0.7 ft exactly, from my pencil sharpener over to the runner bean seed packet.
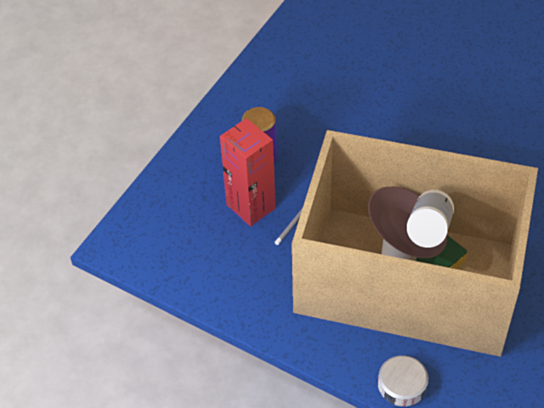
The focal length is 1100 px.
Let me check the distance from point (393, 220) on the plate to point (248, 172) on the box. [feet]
Straight-line distance, point (393, 220) on the plate to point (248, 172) on the box: 0.9 ft.
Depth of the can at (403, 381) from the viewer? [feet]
The distance between the lens and the can at (403, 381) is 6.2 ft.
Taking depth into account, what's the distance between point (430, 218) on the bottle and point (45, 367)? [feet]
From point (430, 218) on the bottle to point (45, 367) it is 3.9 ft.
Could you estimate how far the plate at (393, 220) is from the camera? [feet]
The distance from the camera to the plate at (393, 220) is 6.5 ft.
